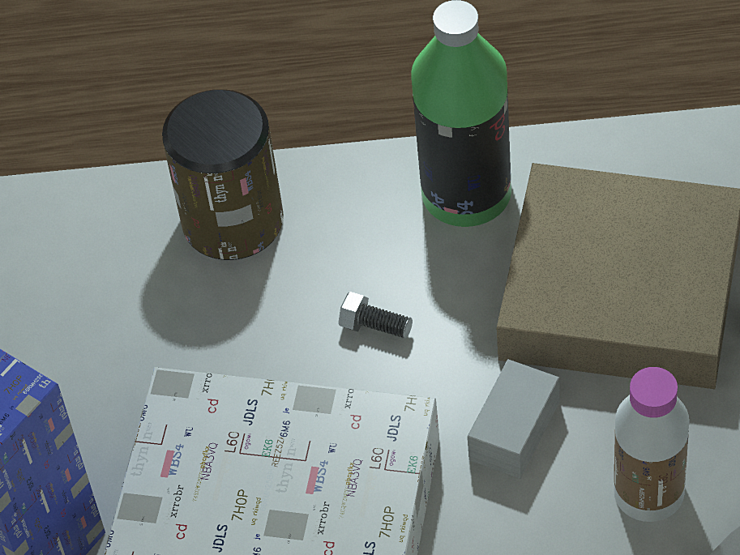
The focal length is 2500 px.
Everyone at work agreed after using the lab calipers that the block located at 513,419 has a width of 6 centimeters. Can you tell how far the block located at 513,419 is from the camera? about 226 centimeters
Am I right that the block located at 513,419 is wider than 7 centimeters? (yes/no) no
